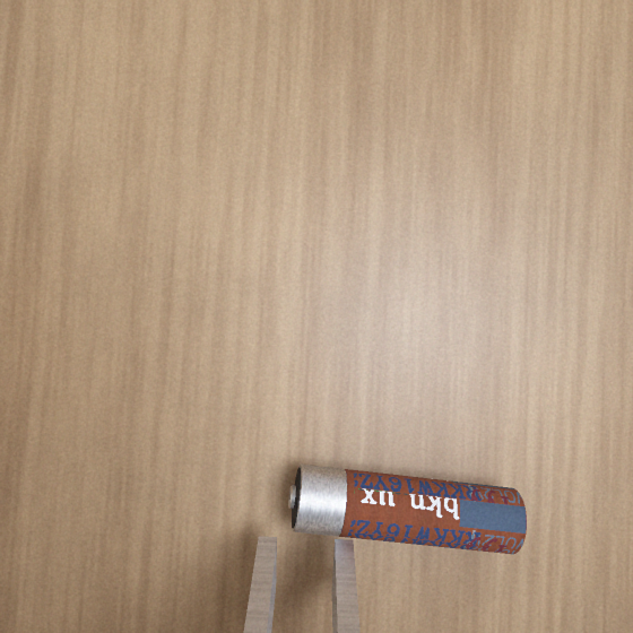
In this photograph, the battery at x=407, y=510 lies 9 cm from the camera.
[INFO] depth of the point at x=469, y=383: 10.3 cm.
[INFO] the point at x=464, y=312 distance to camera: 10.3 cm.
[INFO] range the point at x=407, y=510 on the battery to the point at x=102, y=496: 5 cm.
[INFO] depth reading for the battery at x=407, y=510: 9 cm.
